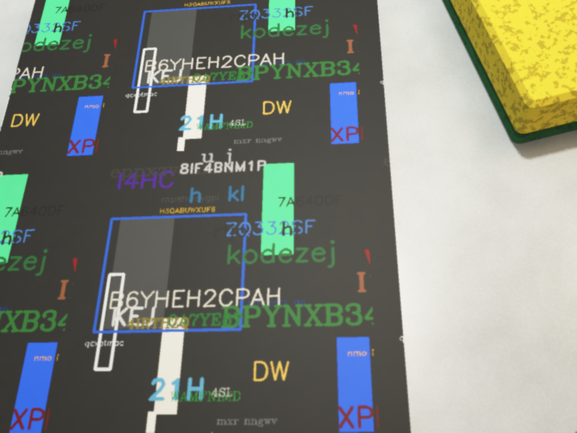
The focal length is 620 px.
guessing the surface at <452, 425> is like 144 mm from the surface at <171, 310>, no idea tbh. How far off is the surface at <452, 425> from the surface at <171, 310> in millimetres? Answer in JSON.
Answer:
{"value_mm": 99}
